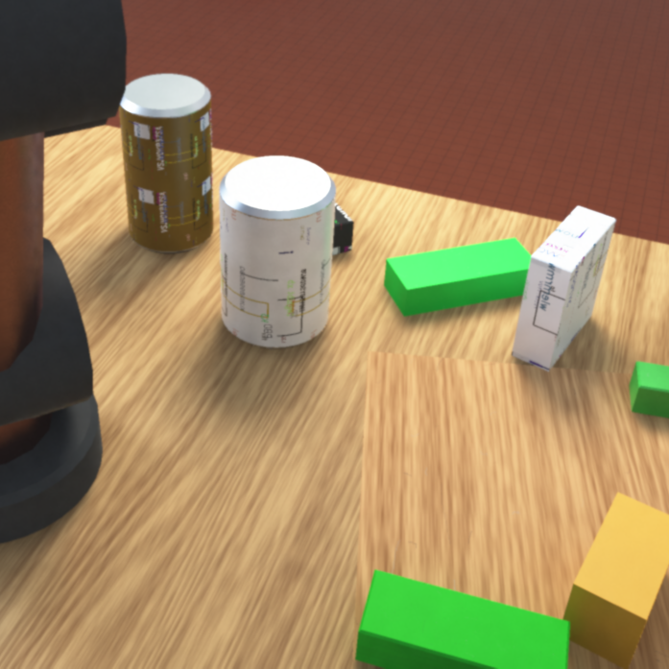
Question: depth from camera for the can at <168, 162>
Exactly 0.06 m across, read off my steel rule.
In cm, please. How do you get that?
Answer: Actual size = 6.0 cm (given)
Endpoints: (124, 165), (211, 162)
Size in the image = √((211 − 124)² + (165 − 162)²) = 87 px
Focal length ≈ 970 px
Depth = focal length × actual size / size in the image = 970 × 6.0 / 87 = 66.9 cm
